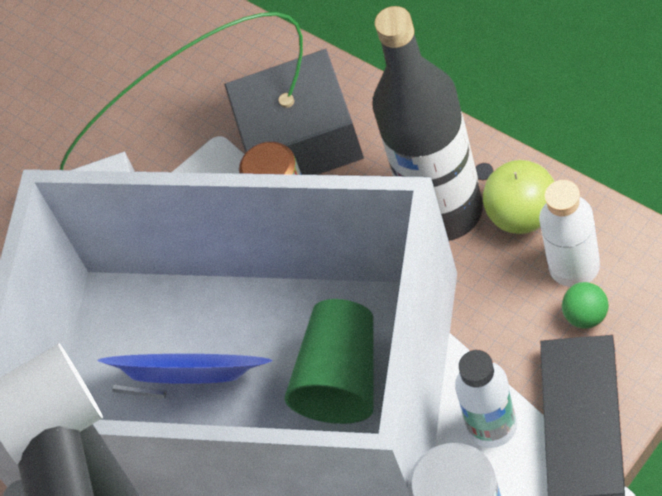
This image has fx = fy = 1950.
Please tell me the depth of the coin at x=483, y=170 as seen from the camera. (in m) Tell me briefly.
The coin at x=483, y=170 sits about 1.89m away.
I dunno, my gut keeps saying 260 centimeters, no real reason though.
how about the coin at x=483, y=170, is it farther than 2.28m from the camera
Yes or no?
no
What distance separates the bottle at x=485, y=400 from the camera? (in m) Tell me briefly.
Approximately 1.67m.
